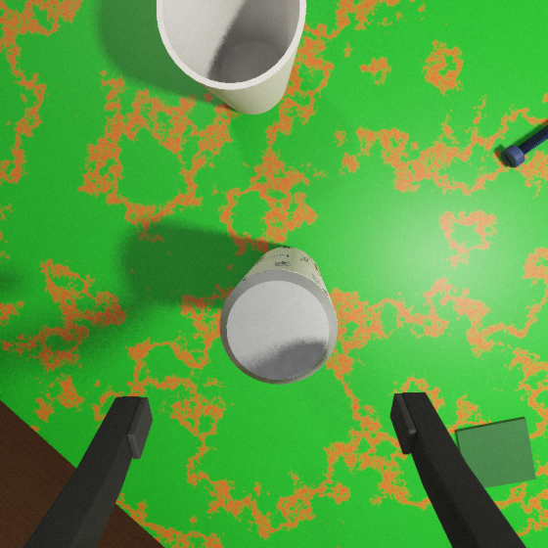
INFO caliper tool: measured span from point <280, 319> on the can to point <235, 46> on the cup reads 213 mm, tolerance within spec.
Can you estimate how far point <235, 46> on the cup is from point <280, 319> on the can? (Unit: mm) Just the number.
213
